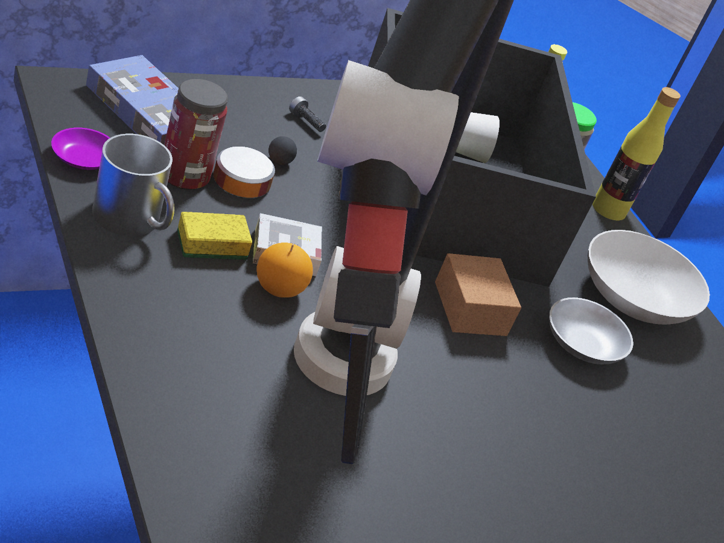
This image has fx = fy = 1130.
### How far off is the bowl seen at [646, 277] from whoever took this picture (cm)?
about 174 cm

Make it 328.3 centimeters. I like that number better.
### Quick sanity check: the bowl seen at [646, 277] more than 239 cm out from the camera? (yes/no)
no

